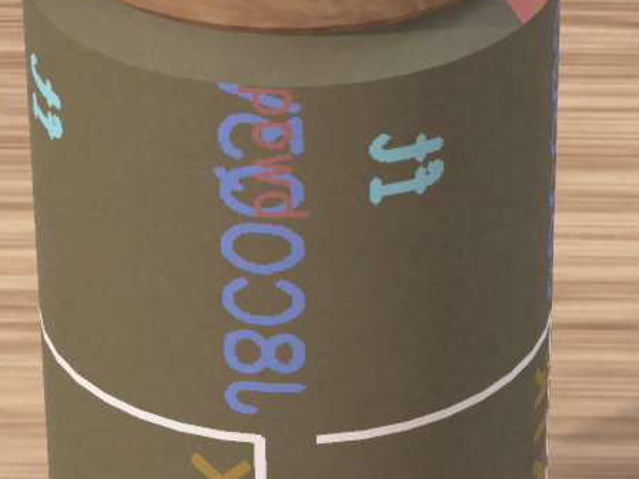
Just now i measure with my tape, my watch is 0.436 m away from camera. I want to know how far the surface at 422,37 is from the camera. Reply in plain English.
The depth of the surface at 422,37 is 0.496 m.
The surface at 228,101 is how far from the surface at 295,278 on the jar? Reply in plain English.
The surface at 295,278 on the jar and the surface at 228,101 are 0.028 m apart.
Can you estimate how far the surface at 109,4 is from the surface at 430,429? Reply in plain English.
Straight-line distance, the surface at 430,429 to the surface at 109,4: 0.075 m.
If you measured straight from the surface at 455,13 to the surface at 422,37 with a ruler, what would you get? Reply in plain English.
The surface at 455,13 and the surface at 422,37 are 0.006 m apart.
